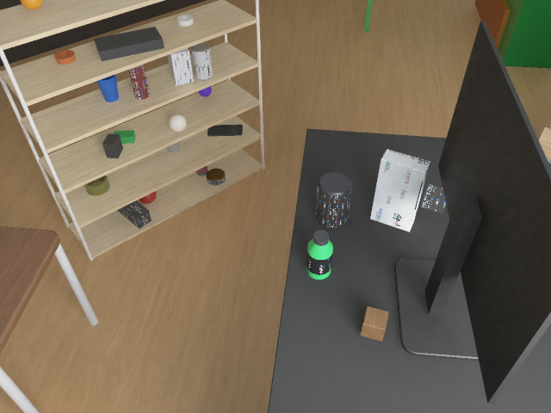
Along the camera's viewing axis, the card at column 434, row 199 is 118 cm out.
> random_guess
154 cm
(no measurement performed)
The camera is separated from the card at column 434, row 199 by 118 cm.
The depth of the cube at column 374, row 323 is 90 cm.
